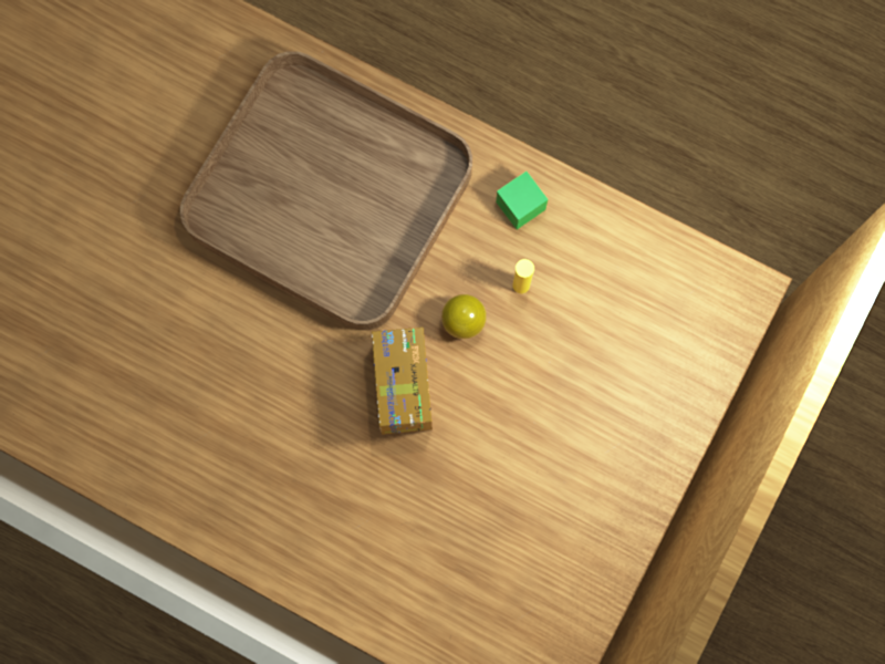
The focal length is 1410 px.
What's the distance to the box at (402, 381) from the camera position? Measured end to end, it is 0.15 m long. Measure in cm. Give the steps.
Physical span ~ 15.0 cm, as given
Edges: (397, 330), (406, 431)
Span in pixels = sqrt((406 - 397)**2 + (431 - 330)**2) = 101 px
Distance from the camera = focal length * physical span / span in pixels = 1410 * 15.0 / 101 = 209.4 cm
